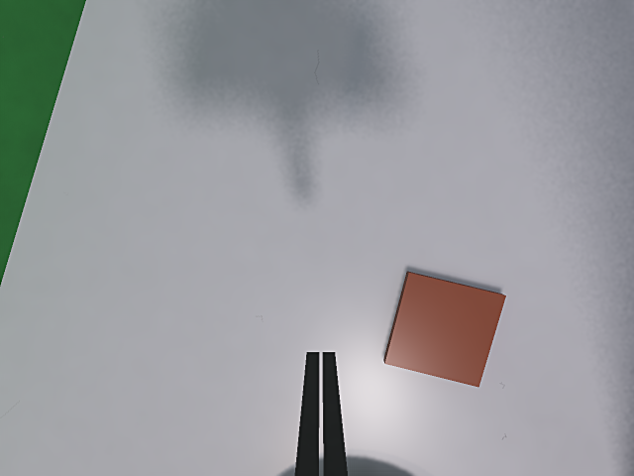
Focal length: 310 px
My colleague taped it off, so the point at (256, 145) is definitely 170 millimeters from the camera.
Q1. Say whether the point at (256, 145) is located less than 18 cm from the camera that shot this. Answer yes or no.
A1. yes

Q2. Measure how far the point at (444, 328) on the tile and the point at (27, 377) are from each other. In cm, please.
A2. 25 cm

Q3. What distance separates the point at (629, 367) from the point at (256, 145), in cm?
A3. 23.8 cm

